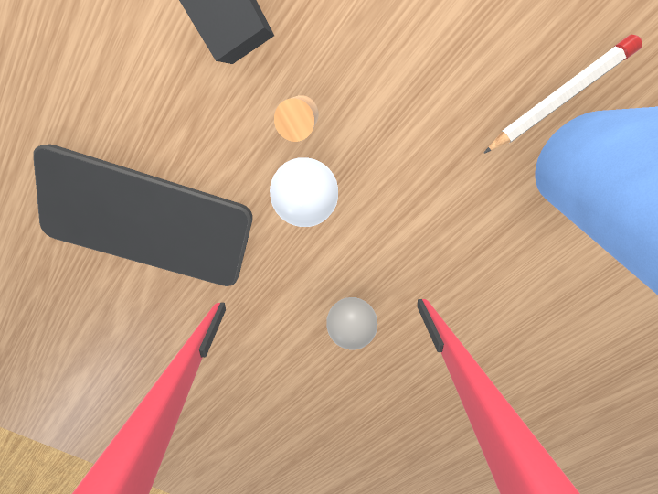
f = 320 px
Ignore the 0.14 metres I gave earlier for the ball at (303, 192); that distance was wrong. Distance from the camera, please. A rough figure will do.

0.18 metres

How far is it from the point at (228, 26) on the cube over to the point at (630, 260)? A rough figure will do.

0.21 metres

